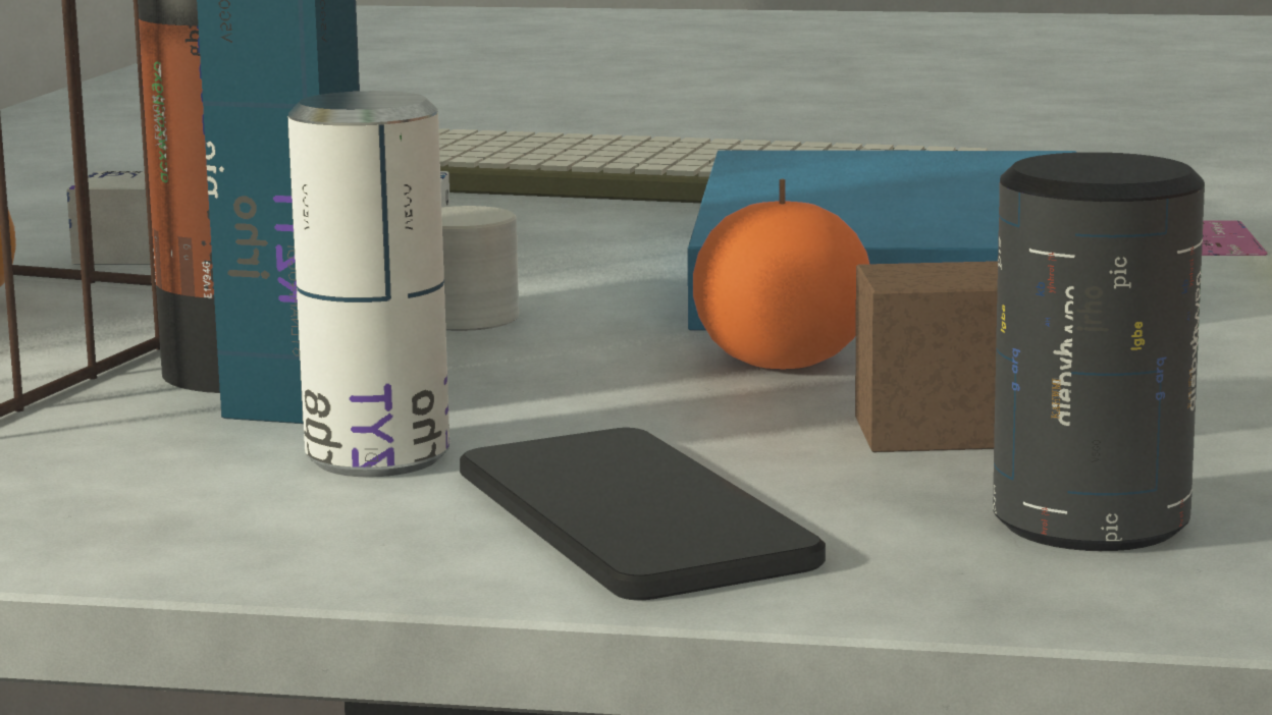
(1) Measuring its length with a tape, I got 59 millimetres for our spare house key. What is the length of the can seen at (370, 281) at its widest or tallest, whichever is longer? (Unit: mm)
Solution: 138 millimetres
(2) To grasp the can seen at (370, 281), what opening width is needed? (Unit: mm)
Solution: 52 millimetres
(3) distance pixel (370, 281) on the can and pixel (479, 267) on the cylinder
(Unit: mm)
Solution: 226 millimetres
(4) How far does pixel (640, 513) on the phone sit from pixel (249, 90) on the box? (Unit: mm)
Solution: 239 millimetres
